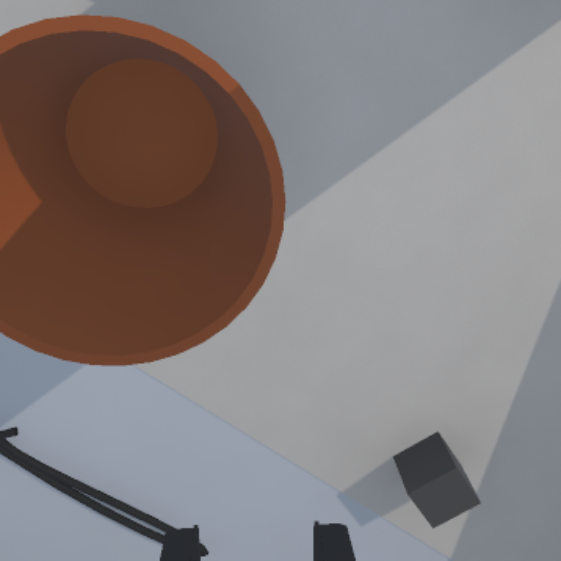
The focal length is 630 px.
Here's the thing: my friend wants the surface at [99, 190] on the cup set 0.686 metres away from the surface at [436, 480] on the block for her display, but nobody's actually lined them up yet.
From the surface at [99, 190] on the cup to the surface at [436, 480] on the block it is 0.177 metres.
